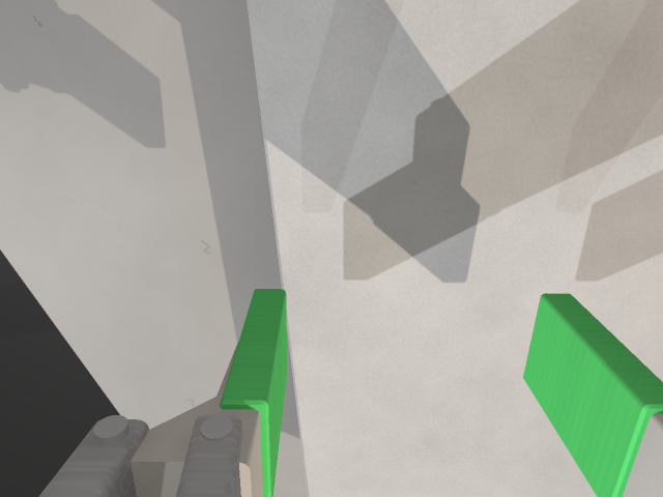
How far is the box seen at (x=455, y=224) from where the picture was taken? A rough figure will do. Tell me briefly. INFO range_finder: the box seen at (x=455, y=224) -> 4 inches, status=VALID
The depth is 4 inches.
